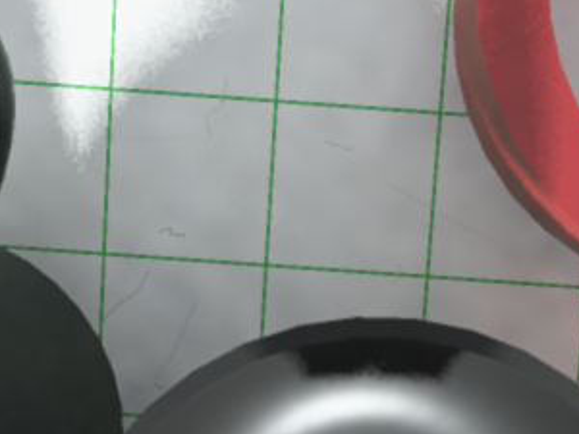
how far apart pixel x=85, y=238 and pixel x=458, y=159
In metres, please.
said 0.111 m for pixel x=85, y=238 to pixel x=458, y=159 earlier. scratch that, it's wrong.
around 0.069 m
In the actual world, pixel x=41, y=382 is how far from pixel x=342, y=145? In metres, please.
around 0.064 m
